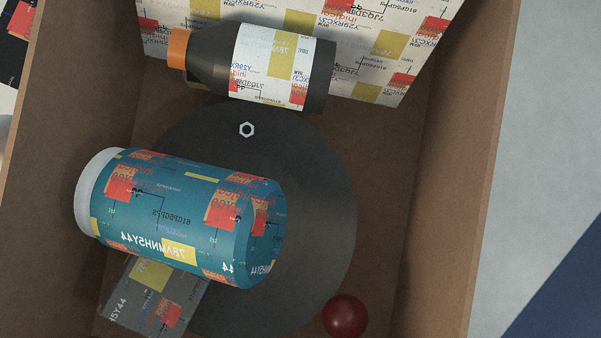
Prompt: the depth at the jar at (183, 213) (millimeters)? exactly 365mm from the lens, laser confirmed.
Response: 365 mm

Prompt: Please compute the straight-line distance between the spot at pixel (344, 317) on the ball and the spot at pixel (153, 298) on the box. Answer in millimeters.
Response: ~158 mm

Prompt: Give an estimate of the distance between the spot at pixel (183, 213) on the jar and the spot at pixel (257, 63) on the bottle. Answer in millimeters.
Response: ~116 mm

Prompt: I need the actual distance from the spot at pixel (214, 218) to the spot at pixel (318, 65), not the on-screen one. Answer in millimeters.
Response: ~129 mm

